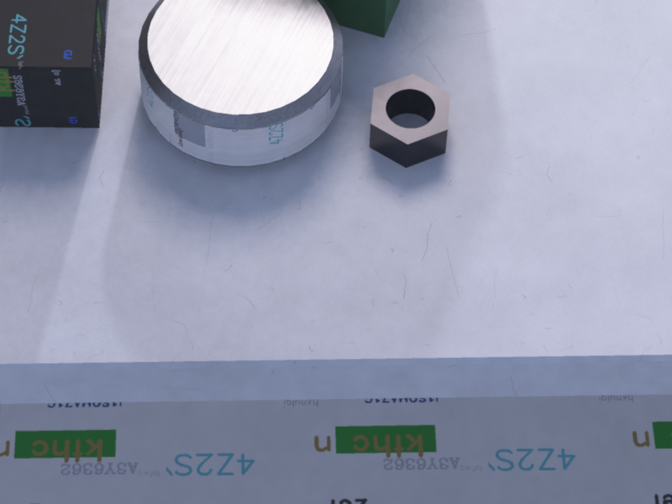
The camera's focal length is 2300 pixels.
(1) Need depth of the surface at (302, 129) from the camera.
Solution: 94.5 cm
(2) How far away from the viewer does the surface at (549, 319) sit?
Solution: 91.8 cm
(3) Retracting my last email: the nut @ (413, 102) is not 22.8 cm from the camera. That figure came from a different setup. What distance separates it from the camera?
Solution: 96.7 cm
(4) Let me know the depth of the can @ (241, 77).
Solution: 93.9 cm
